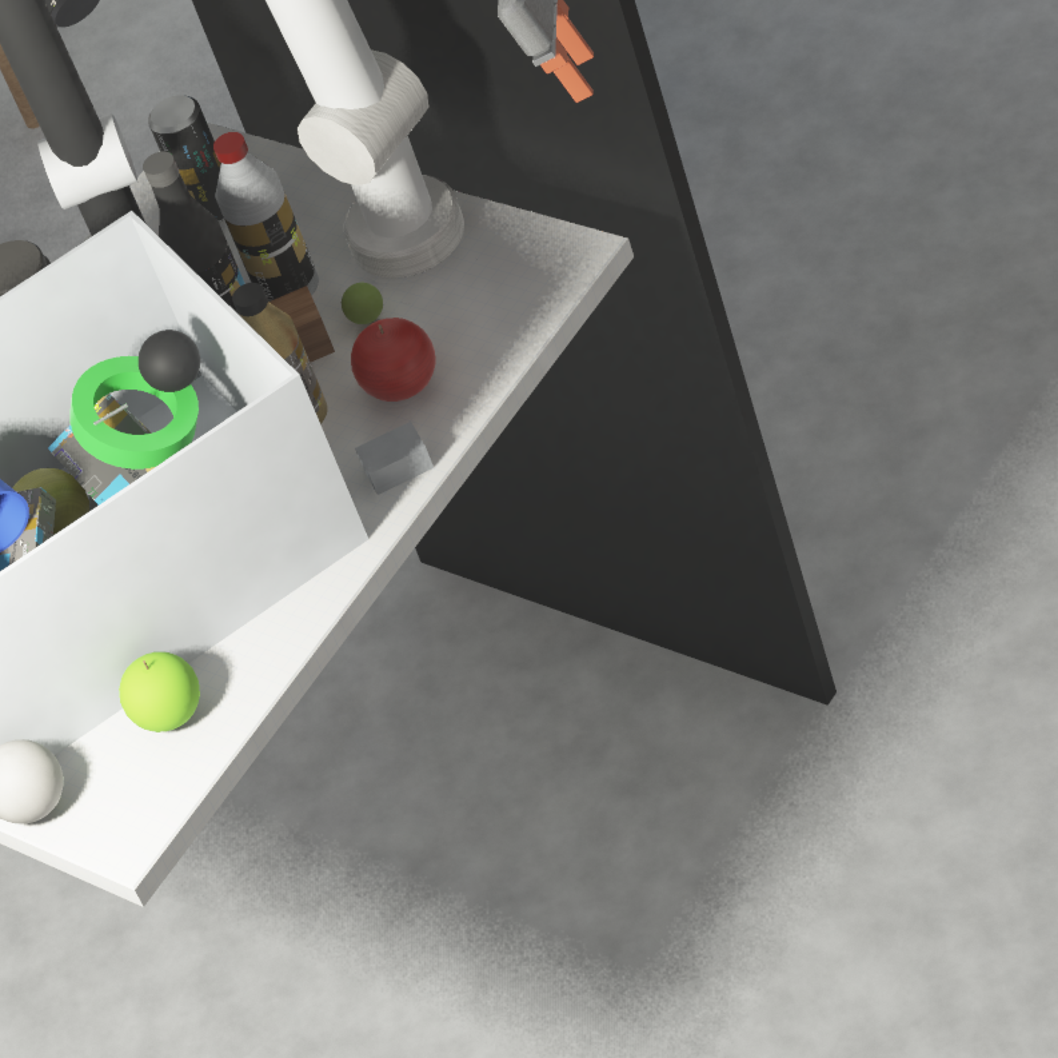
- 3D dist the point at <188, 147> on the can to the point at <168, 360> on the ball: 0.35 m
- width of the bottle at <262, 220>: 0.06 m
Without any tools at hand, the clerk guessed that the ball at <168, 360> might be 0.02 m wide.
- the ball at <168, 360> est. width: 0.06 m
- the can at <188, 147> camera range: 3.48 m
